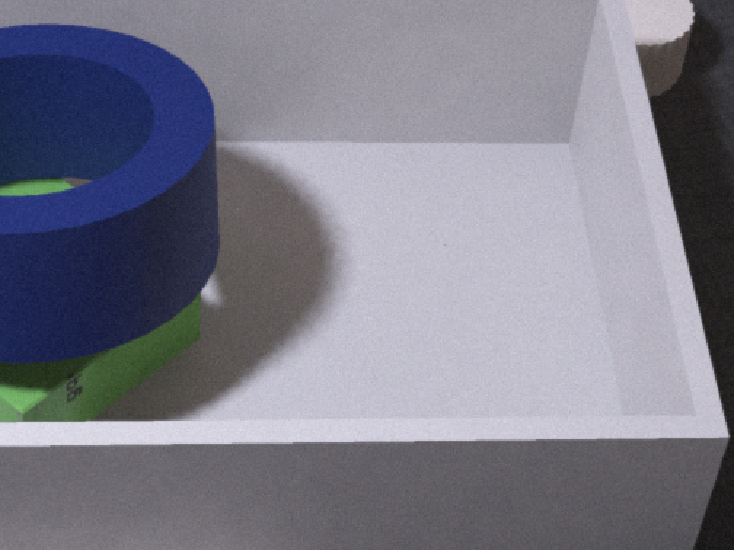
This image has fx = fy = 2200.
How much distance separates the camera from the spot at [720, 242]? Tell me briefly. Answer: The spot at [720, 242] sits about 78 centimeters away.
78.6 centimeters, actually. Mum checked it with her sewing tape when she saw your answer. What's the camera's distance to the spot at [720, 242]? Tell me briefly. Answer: I'll go with the given 78.6 centimeters.
